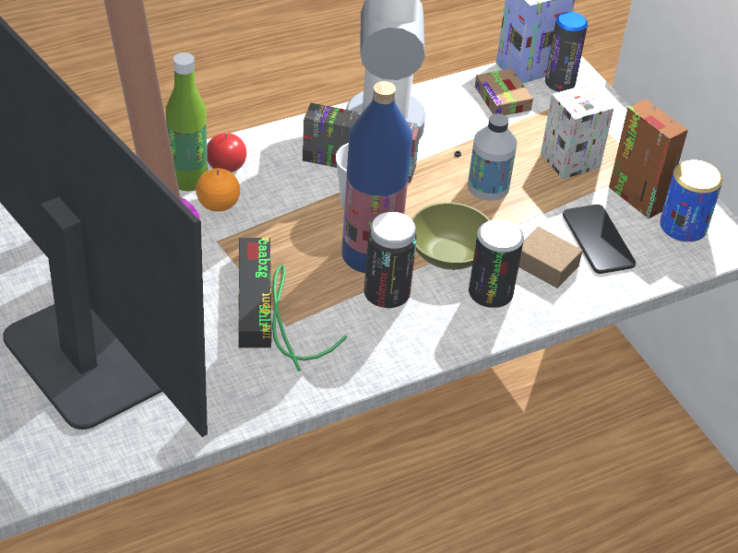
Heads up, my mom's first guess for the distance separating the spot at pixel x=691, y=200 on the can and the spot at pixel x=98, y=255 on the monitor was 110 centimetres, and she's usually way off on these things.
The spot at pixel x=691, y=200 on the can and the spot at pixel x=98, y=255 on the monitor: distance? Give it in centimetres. About 90 centimetres.
